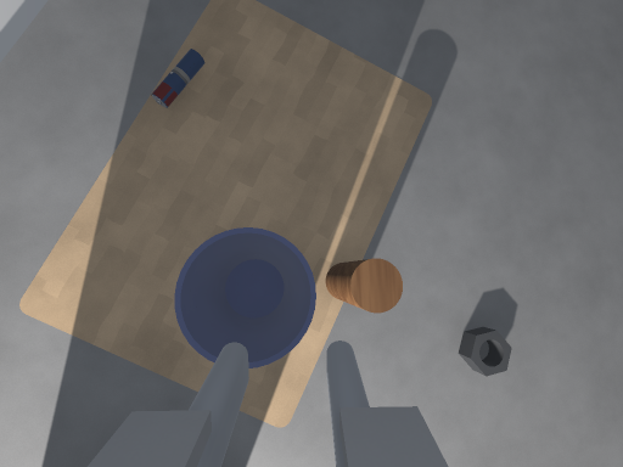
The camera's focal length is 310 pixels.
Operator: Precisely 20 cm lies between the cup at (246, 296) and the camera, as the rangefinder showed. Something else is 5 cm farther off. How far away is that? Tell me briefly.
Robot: That would be 25 cm.
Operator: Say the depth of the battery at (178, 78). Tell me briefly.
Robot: The z-distance from the camera to the battery at (178, 78) is 20.4 cm.
